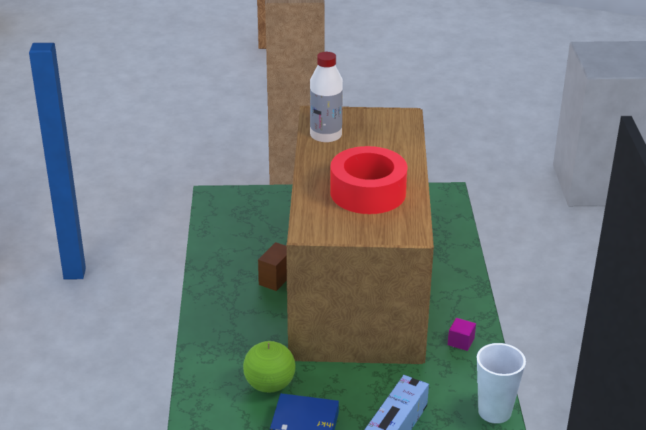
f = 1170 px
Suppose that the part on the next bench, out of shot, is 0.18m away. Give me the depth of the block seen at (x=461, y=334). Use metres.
I'd say 1.8m.
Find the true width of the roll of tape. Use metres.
Roughly 0.1m.
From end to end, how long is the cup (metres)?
Roughly 0.1m.
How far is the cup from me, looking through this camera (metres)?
About 1.6m.
